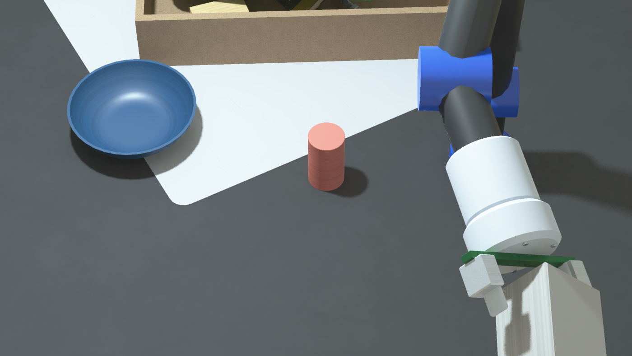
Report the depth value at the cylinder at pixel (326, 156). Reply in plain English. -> I'd say 5.4 feet.
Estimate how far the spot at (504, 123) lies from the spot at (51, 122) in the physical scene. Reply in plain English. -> Estimated: 1.7 feet.
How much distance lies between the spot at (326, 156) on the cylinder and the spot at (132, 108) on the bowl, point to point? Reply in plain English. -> I'd say 0.8 feet.
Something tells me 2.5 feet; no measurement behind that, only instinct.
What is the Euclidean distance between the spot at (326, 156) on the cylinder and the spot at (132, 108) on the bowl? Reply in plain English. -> About 0.8 feet.
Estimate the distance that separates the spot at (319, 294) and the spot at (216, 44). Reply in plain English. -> Approximately 1.1 feet.
